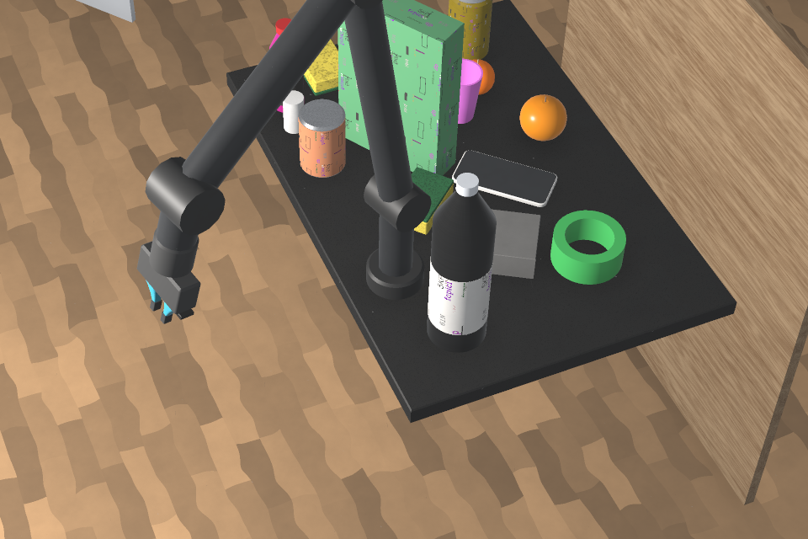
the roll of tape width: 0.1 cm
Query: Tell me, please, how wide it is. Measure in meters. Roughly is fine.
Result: 0.1 cm can't be right. It looks like about 0.1 meters.
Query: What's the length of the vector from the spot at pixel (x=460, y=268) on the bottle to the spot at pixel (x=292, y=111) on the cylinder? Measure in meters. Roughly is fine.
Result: 0.5 meters
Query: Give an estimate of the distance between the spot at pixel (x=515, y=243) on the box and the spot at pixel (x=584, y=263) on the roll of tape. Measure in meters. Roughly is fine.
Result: 0.1 meters
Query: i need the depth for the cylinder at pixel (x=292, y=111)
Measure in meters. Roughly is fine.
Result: 2.6 meters
